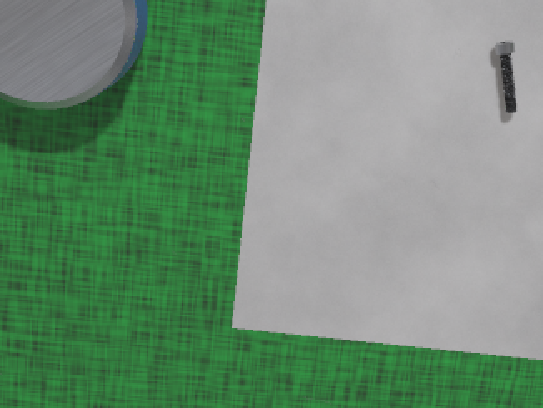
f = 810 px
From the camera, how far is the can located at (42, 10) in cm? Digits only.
36
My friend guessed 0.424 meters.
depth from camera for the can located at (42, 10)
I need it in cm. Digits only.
36
